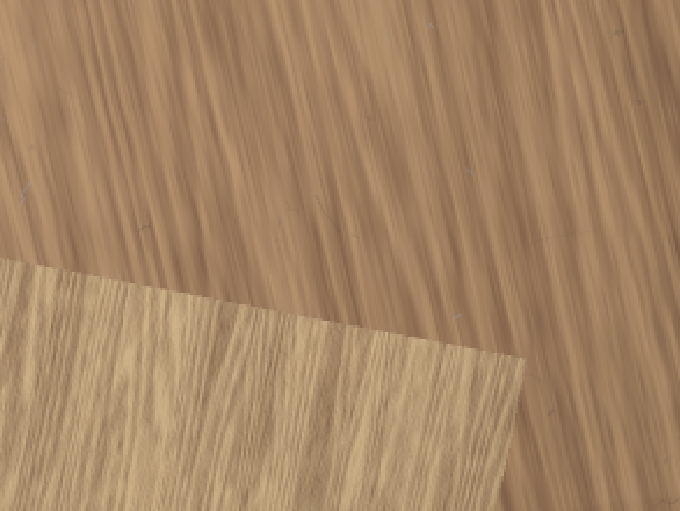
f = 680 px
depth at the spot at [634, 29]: 30.9 centimetres.
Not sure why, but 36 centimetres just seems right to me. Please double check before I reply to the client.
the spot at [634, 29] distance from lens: 30.9 centimetres.
